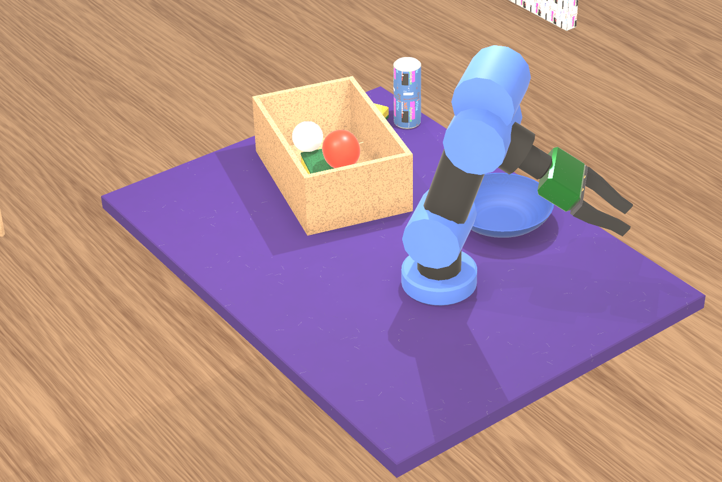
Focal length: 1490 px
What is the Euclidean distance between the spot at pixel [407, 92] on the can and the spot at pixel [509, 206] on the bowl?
Roughly 33 centimetres.
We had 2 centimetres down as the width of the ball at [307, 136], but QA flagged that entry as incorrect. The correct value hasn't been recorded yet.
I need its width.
Around 6 centimetres across.
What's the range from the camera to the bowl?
266 centimetres, roughly.
